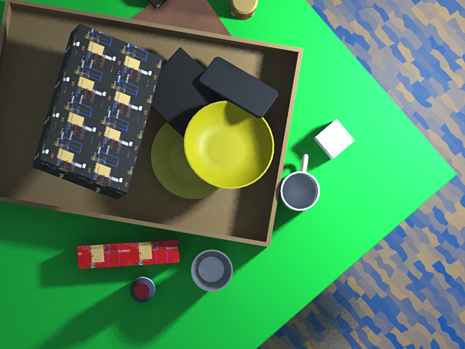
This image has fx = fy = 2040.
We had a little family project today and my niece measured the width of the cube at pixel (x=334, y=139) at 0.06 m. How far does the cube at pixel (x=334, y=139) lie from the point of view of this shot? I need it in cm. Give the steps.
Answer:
Real size ≈ 6.0 cm (from the question)
Edges: (323, 148), (345, 129)
Size in the image = √((345 − 323)² + (148 − 129)²) = 29 px
Distance = focal length × real size ÷ size in the image = 2040 × 6.0 ÷ 29 = 422.1 cm
